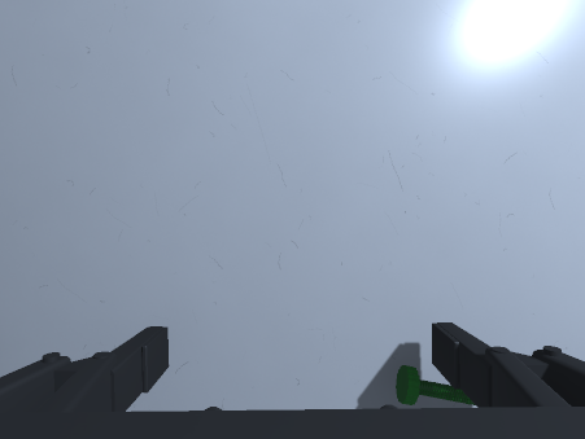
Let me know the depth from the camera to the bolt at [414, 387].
0.144 m.

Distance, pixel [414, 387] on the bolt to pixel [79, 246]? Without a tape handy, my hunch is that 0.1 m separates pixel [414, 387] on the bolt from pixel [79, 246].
0.146 m.

